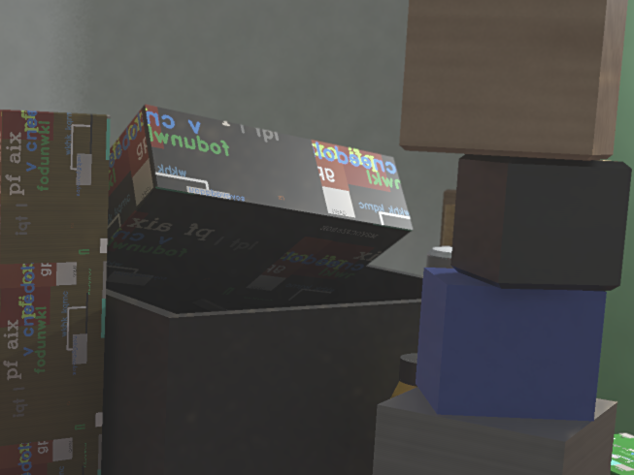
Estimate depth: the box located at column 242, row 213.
27.1 in
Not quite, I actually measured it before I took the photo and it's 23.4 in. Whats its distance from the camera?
23.4 in
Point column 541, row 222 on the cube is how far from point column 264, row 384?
13.3 in
